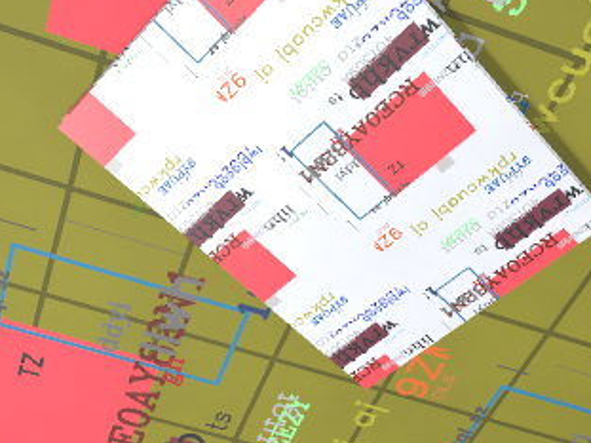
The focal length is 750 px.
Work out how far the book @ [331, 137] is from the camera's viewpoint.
27.8 centimetres
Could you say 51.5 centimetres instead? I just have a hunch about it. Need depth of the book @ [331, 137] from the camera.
27.8 centimetres
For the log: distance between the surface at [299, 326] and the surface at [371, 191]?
6.7 centimetres
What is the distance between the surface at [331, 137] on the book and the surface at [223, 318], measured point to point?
9.5 centimetres
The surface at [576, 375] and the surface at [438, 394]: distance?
6 centimetres
